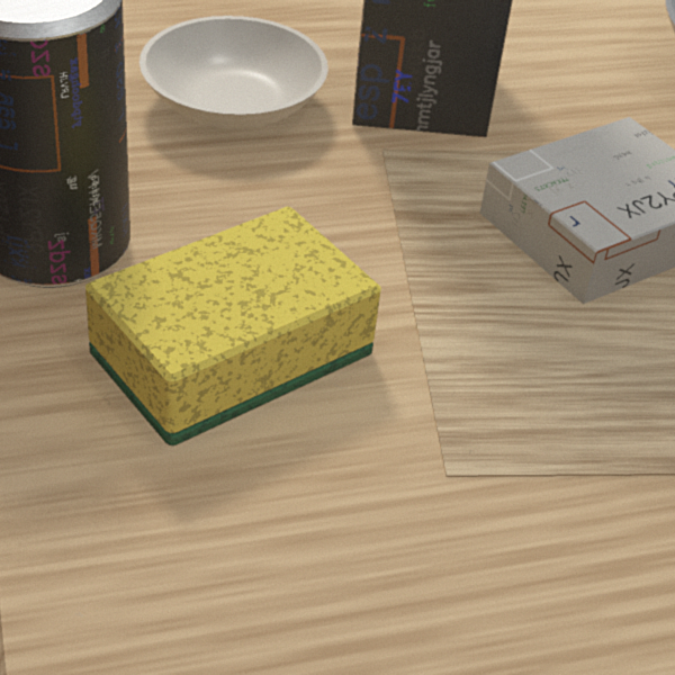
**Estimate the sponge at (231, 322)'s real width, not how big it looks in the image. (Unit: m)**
It measures about 0.069m.

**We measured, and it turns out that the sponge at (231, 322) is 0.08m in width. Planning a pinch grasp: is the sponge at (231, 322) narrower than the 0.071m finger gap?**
no

